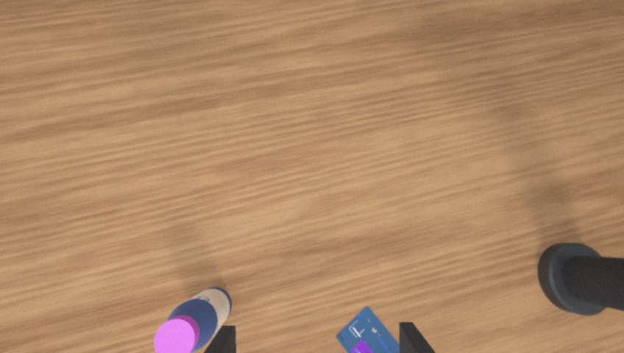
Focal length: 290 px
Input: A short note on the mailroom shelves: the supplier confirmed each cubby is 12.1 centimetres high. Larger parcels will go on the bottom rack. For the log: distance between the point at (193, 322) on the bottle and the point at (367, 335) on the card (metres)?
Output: 0.215
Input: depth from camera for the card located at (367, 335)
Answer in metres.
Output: 0.355
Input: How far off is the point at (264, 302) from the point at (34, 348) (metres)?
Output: 0.254
